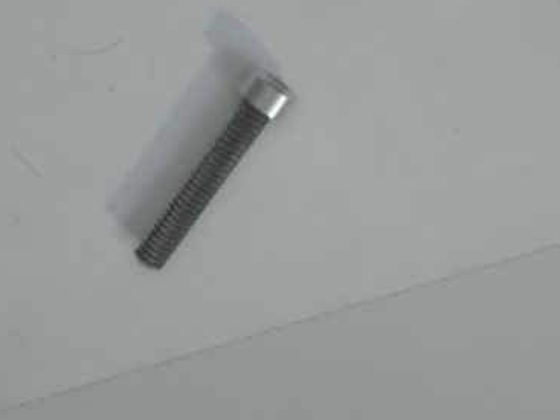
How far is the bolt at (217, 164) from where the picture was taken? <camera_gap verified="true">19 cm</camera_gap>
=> 19 cm
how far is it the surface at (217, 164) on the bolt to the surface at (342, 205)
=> 3.1 cm
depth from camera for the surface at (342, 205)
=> 20.4 cm
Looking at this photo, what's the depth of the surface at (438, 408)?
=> 22.4 cm
